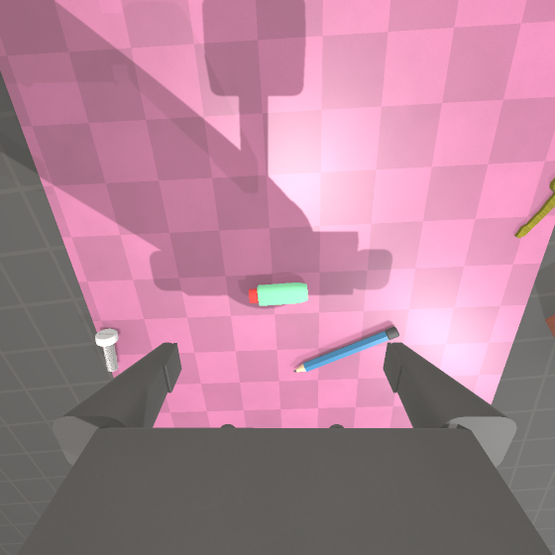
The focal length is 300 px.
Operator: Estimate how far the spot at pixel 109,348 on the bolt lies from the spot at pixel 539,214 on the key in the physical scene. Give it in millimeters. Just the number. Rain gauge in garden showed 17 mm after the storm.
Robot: 316
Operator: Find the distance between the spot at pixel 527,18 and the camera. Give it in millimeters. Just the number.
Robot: 153
